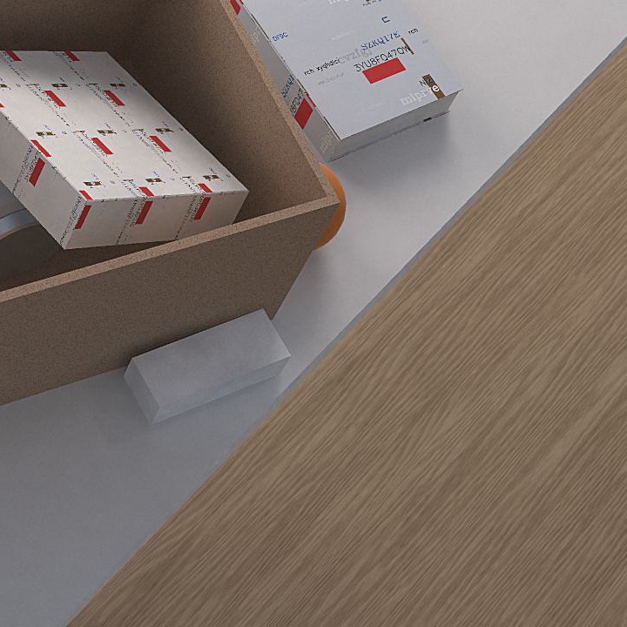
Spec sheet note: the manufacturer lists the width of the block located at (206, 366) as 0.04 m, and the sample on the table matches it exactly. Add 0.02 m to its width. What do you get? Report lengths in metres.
0.06 m.
